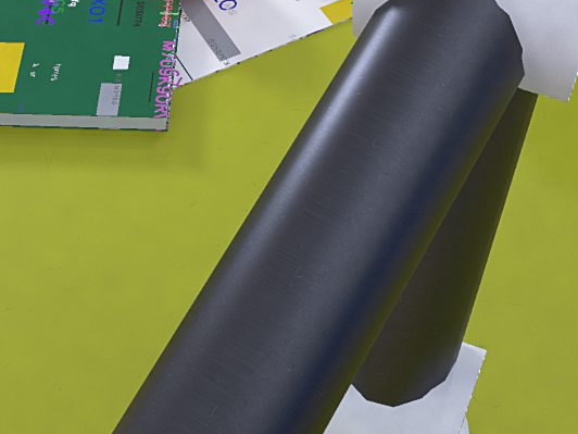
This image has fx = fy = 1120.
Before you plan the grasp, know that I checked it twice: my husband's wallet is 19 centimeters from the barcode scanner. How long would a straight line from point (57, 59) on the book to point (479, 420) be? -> Roughly 48.8 centimeters in a straight line.
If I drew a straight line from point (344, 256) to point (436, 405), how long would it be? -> I get 25.9 centimeters.
